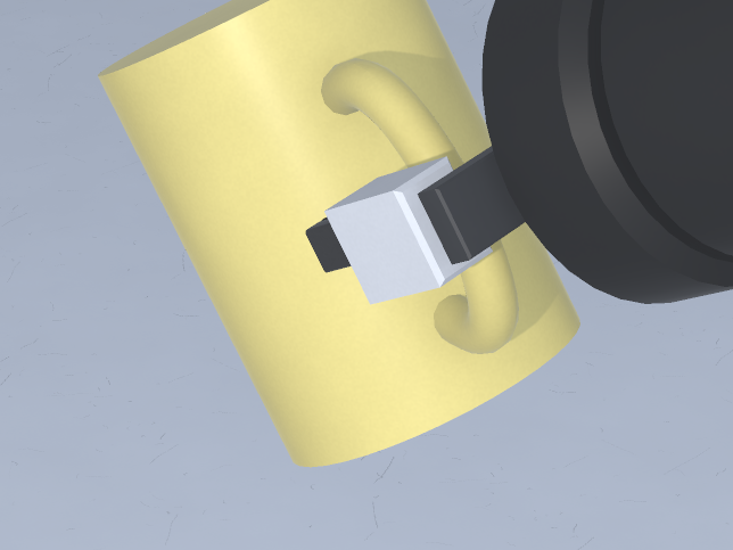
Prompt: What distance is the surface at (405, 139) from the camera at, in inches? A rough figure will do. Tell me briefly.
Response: Estimated at 20 inches.

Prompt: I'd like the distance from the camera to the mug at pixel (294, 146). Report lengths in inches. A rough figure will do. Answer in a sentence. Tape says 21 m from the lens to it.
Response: That 21 m doesn't fit this picture. I'd estimate 21 inches.

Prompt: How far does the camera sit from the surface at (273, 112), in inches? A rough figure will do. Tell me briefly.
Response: 21 inches or so.

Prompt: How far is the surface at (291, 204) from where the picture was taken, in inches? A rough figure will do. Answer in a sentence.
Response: The camera is 21 inches from the surface at (291, 204).

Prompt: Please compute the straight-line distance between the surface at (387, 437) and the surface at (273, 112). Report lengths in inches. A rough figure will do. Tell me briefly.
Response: About 3 inches apart.

